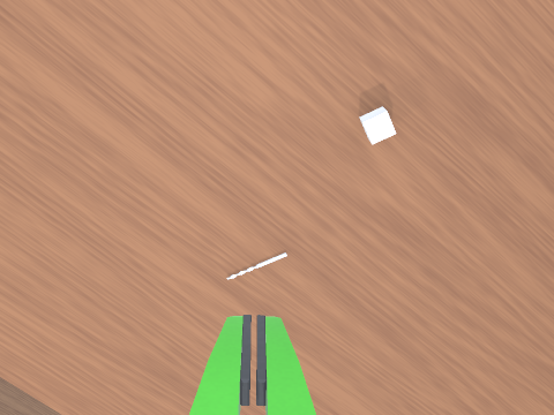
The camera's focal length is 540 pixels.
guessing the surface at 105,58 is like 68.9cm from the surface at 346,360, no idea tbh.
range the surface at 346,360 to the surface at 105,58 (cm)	33.2
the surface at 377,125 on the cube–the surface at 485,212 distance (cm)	12.4
